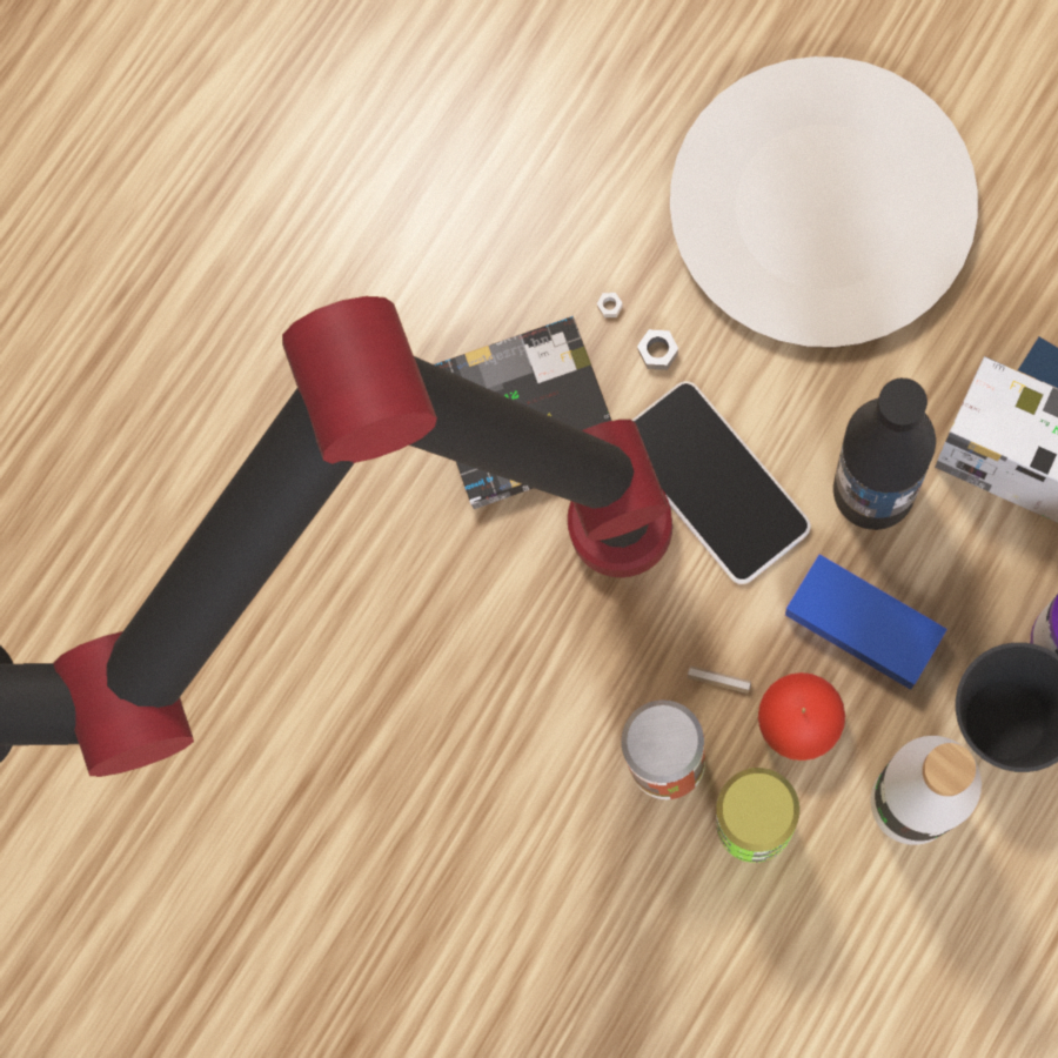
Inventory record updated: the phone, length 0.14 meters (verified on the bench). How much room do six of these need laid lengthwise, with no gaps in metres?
Going by the figure you gave, it's 0.84 meters.
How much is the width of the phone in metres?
0.07 meters
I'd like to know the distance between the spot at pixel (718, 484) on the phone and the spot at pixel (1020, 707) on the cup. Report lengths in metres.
0.26 meters
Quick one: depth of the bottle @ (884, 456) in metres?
The camera is 1.26 meters from the bottle @ (884, 456).
